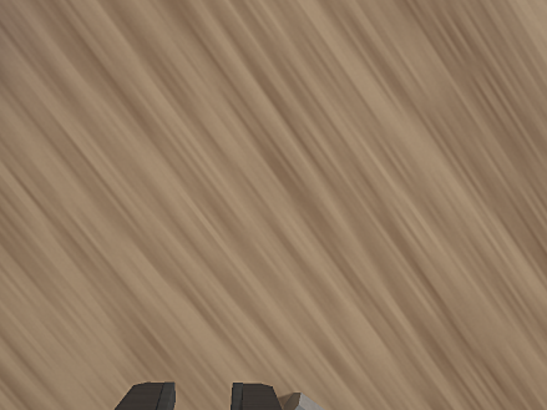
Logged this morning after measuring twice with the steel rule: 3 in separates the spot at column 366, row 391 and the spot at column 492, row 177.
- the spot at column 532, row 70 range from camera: 6 in
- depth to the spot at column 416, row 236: 6 in
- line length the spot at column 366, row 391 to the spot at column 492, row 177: 3 in
